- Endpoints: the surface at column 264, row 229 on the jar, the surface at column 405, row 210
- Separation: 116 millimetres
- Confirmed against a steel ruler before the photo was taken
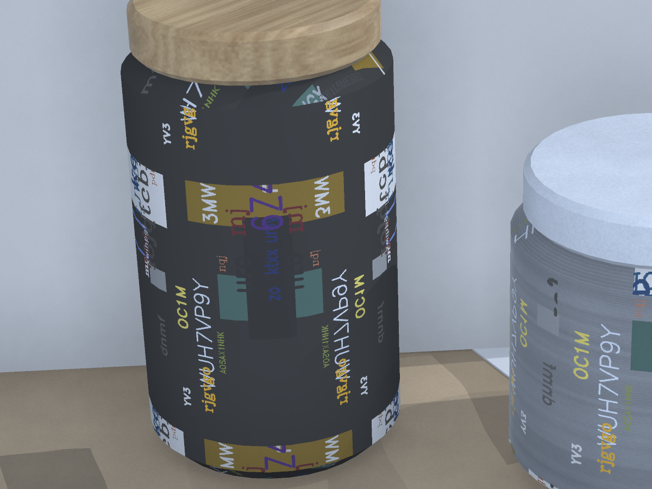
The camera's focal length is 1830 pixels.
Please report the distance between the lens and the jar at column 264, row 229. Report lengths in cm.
61

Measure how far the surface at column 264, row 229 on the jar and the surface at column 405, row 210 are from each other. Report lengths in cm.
11.6

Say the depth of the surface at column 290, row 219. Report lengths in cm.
61

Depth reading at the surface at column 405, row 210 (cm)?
71.4

